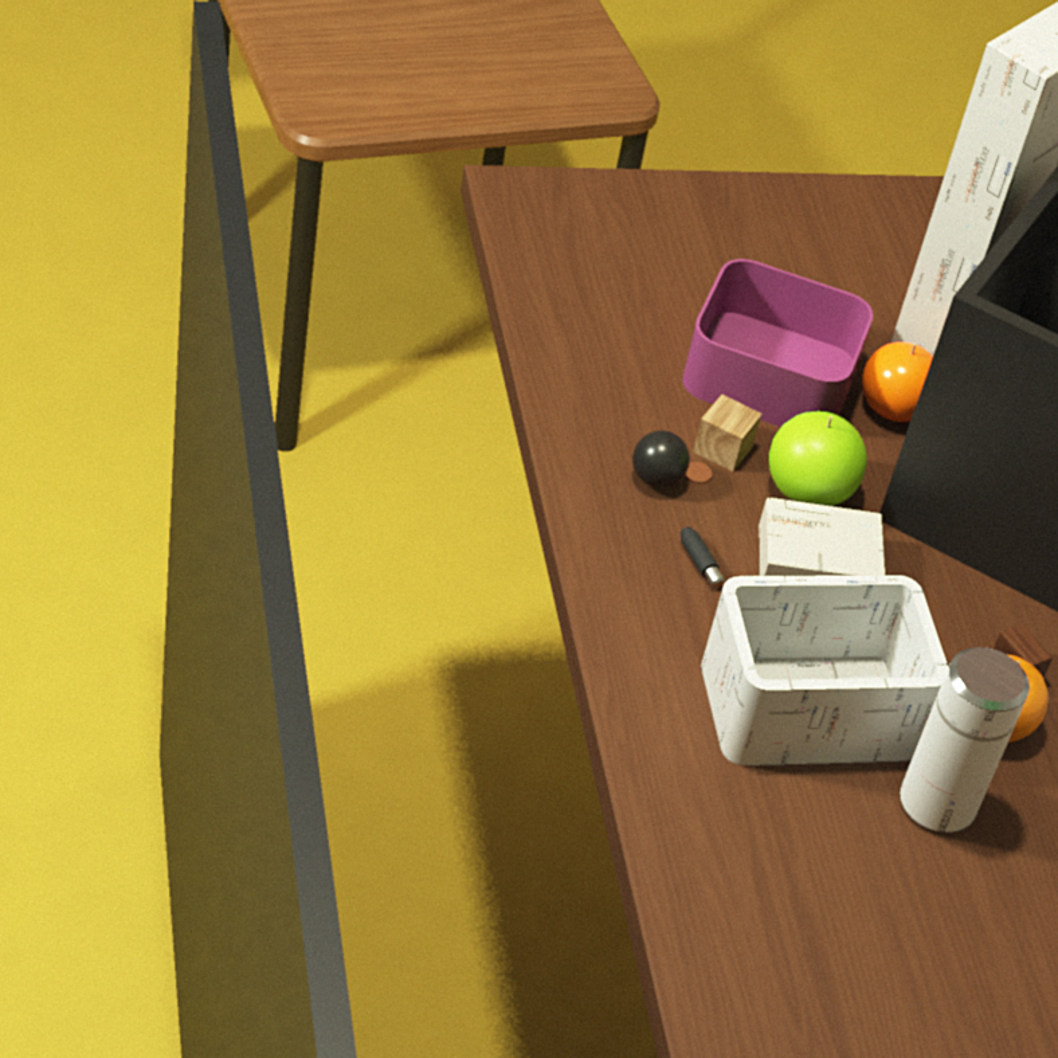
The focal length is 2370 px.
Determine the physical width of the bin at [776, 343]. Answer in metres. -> 0.13 m
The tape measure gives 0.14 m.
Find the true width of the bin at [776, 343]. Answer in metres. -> 0.14 m
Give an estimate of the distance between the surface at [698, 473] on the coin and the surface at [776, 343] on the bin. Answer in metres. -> 0.18 m
